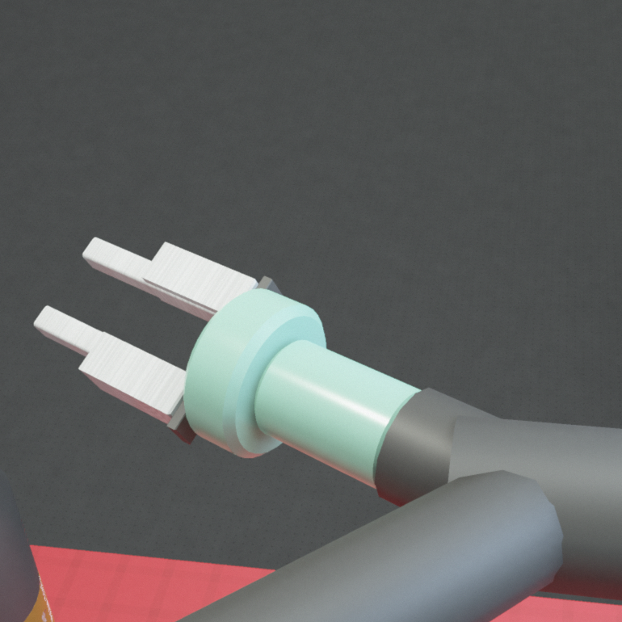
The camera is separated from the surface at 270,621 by 39 centimeters.
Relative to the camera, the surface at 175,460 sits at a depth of 222 centimeters.
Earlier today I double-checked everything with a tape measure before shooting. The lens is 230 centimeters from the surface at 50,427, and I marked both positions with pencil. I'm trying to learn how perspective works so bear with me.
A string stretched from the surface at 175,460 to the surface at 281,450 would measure 20 centimeters.
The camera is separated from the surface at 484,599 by 44 centimeters.
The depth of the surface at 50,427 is 230 centimeters.
